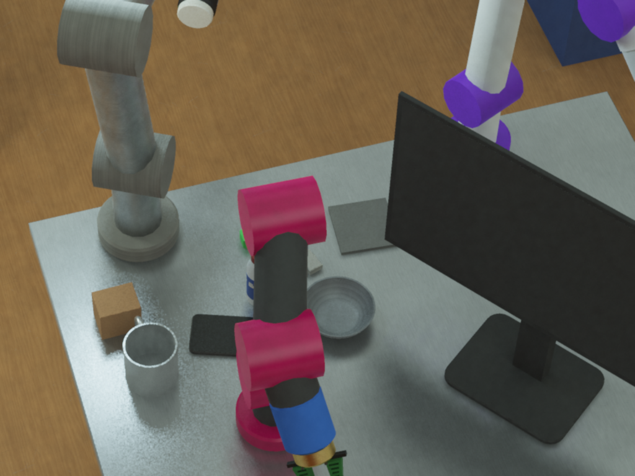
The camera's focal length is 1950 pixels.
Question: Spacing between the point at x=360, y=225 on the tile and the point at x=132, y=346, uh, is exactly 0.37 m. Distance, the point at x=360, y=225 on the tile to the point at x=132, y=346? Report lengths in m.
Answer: 0.37

